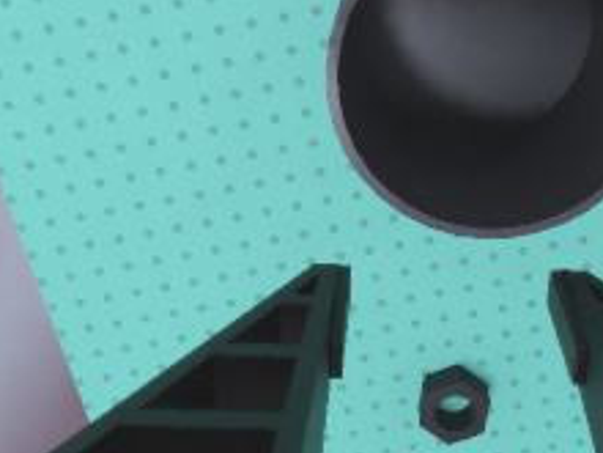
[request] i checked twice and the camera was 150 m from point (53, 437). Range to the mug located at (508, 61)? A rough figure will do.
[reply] Maybe 29 centimeters.
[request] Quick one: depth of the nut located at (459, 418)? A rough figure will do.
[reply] Somewhere near 35 centimeters.
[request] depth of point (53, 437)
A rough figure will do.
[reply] That 150 m doesn't fit this picture. I'd estimate 152 centimeters.
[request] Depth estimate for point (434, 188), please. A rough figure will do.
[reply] 26 centimeters.
